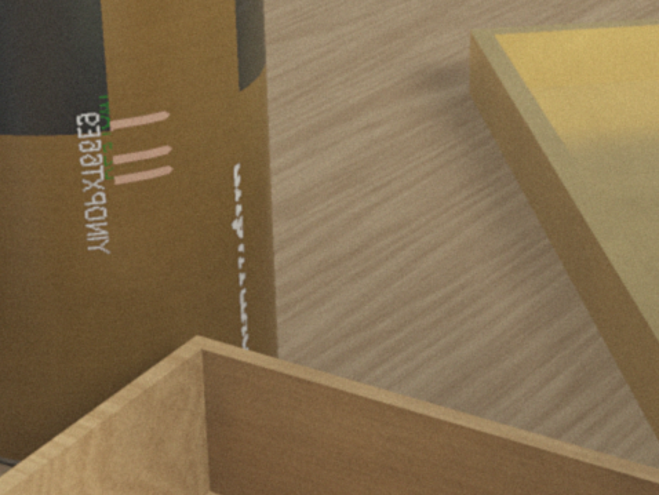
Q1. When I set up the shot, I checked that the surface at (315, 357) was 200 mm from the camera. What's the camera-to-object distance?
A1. 200 mm

